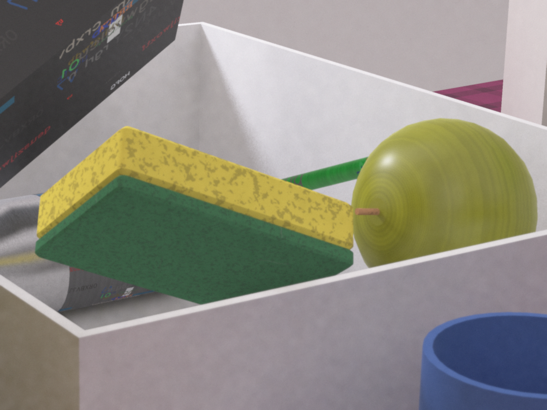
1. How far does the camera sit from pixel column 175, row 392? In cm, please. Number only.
47.4
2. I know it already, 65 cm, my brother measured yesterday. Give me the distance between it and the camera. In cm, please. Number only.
65
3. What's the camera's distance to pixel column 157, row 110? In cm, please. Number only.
126
